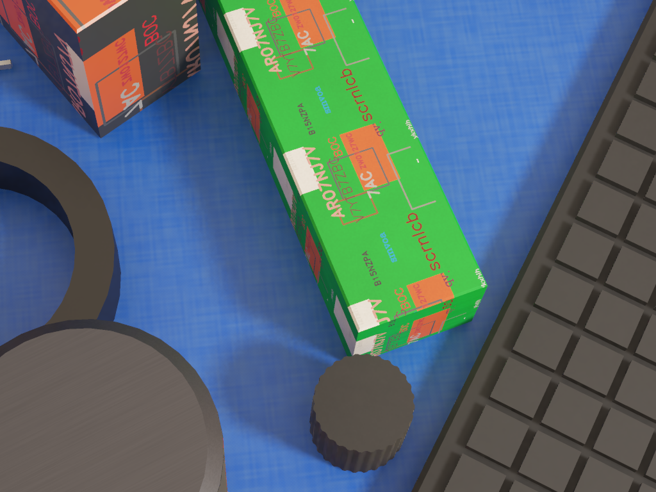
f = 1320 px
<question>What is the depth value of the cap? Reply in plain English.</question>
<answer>The distance from the camera to the cap is 16.9 inches.</answer>
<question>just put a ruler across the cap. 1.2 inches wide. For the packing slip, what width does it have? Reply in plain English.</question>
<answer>The physical width of the cap comes out to 1.2 inches.</answer>
